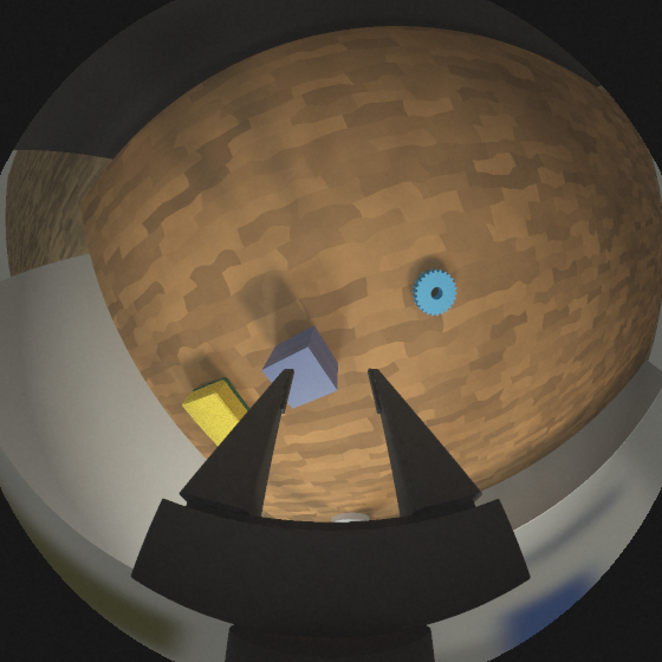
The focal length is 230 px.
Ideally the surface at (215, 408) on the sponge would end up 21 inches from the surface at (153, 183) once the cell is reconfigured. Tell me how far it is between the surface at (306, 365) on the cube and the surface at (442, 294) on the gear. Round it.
about 6 inches
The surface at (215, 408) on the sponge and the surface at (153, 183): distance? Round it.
about 11 inches
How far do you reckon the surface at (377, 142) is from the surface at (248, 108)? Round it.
about 6 inches
